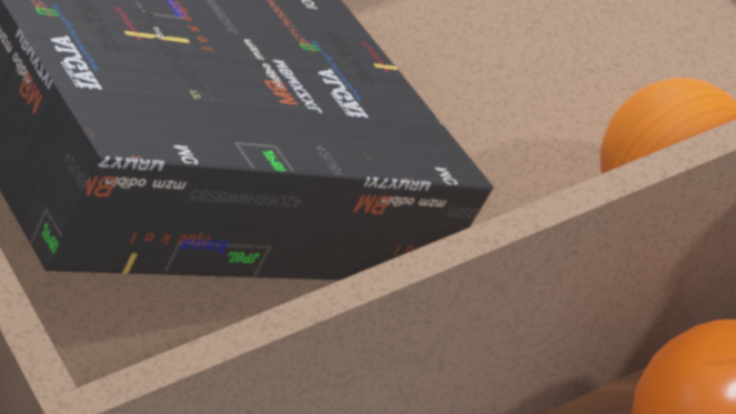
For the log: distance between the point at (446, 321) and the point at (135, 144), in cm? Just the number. 13.5
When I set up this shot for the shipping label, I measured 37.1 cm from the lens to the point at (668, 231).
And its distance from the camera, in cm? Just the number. 37.1
